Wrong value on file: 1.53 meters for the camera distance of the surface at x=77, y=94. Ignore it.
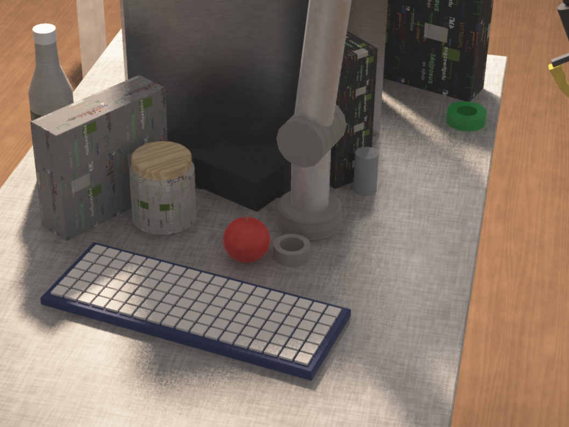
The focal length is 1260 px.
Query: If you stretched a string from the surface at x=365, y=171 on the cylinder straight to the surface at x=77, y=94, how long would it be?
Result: 0.53 meters
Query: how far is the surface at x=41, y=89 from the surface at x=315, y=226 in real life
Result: 0.41 meters
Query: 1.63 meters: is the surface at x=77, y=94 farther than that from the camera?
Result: Yes
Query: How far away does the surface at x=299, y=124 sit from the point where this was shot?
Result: 1.59 meters
